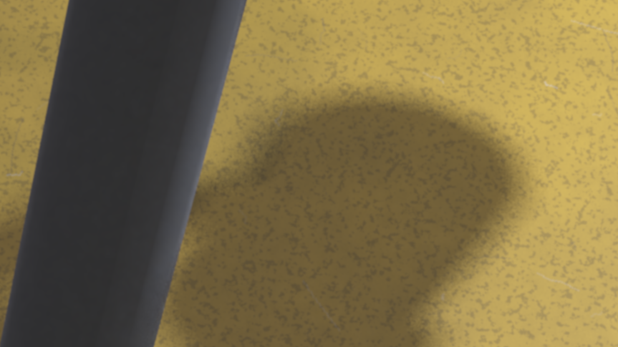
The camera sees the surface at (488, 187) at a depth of 1348 millimeters.
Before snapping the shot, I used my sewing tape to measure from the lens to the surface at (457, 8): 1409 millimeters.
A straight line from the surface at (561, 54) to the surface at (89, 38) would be 612 millimeters long.
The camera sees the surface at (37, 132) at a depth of 1336 millimeters.
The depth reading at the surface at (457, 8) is 1409 millimeters.
